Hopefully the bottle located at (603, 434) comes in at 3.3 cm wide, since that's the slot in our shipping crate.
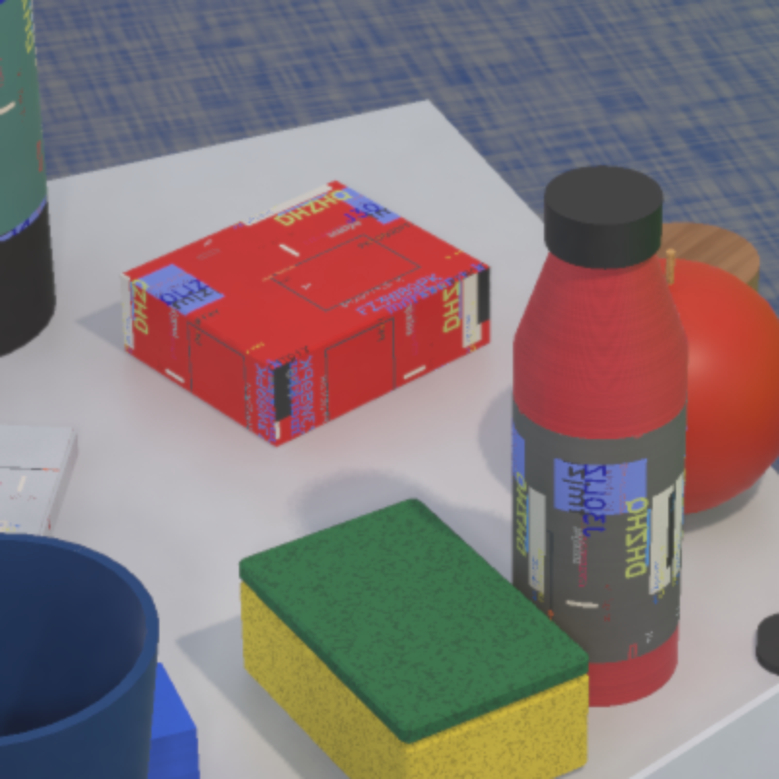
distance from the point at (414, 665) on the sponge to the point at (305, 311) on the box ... 19 cm
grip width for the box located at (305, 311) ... 9.8 cm
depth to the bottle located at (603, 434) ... 89.8 cm
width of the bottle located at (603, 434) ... 4.4 cm
